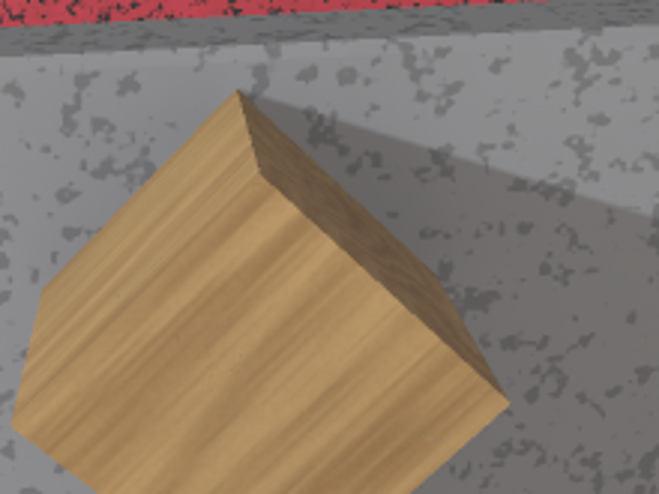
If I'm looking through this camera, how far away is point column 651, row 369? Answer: Roughly 8.1in from the viewpoint.
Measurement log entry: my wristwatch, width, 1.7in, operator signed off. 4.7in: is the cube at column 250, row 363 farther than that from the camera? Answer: yes
